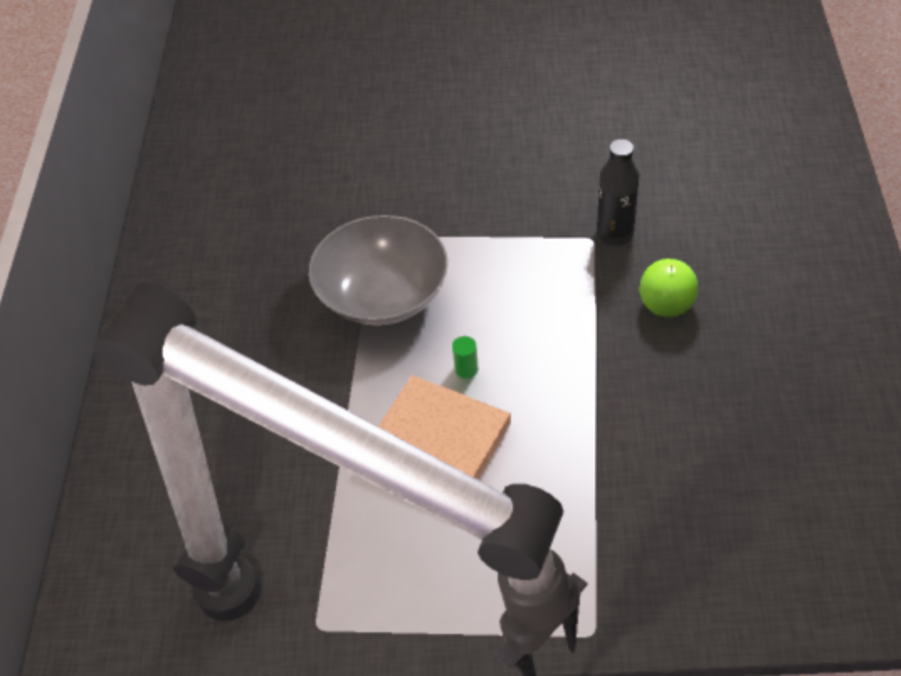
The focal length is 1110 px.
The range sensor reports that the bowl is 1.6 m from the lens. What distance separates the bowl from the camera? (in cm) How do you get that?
Depth = 160.0 cm (from the question)
Answer: 160.0 cm
